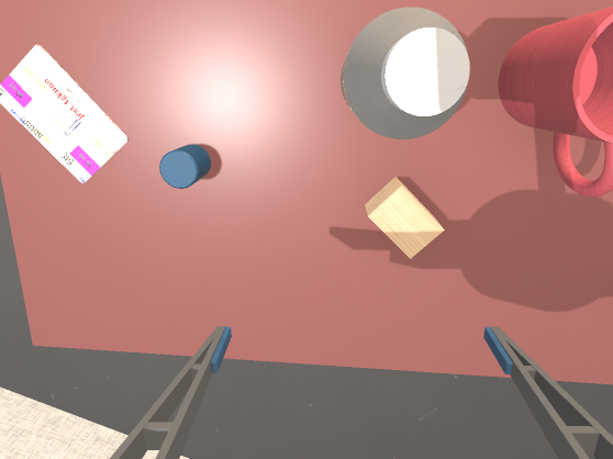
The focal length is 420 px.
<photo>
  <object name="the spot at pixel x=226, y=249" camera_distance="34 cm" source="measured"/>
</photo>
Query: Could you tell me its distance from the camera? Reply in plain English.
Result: I'll go with the given 34 cm.
